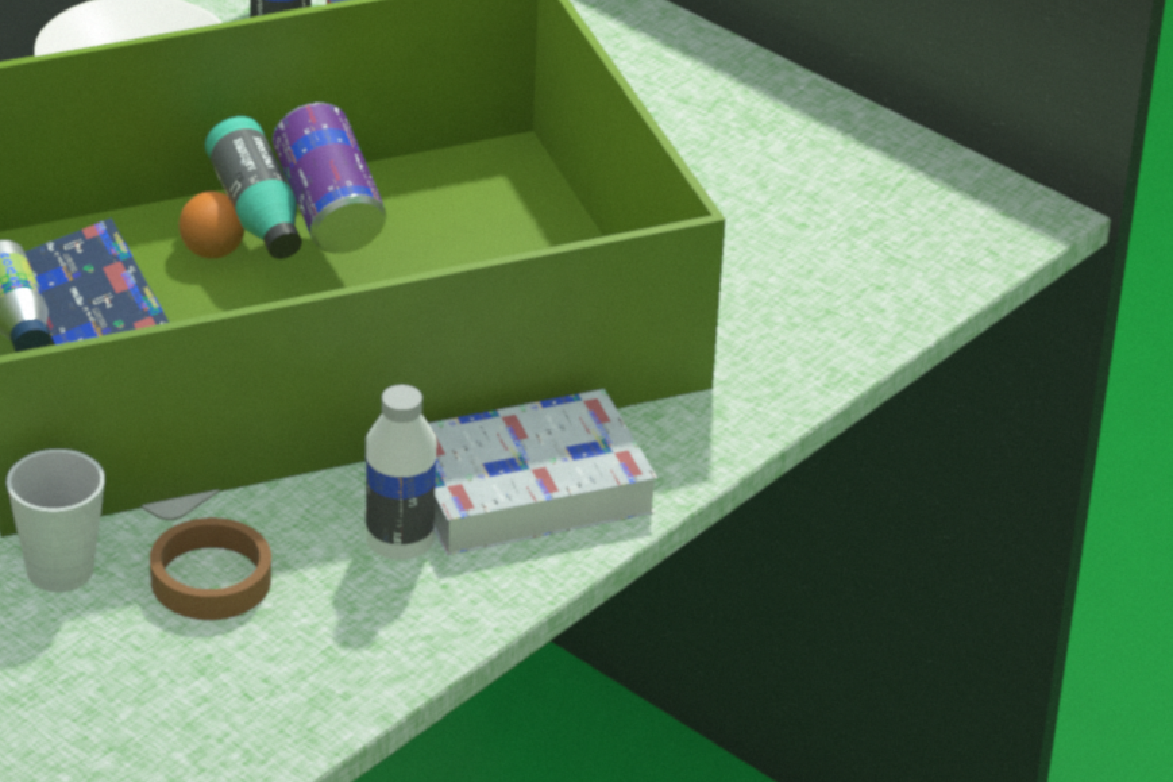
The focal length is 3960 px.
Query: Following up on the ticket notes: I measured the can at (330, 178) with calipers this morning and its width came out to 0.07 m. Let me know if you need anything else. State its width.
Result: 0.07 m
